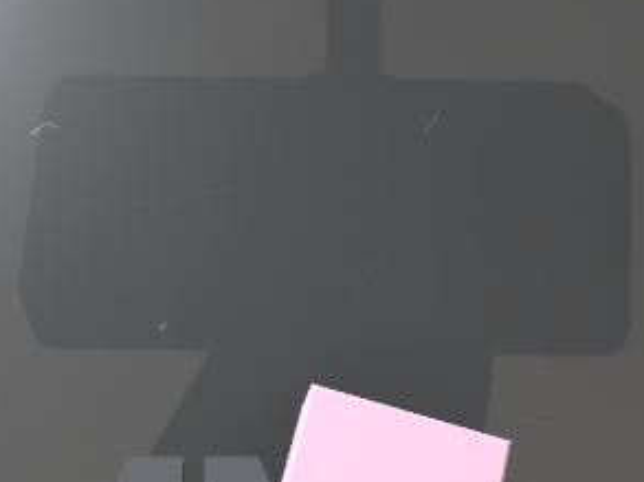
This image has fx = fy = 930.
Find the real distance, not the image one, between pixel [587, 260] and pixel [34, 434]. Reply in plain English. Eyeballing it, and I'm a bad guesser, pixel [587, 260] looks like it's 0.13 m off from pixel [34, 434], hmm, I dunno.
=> Estimated: 0.17 m.
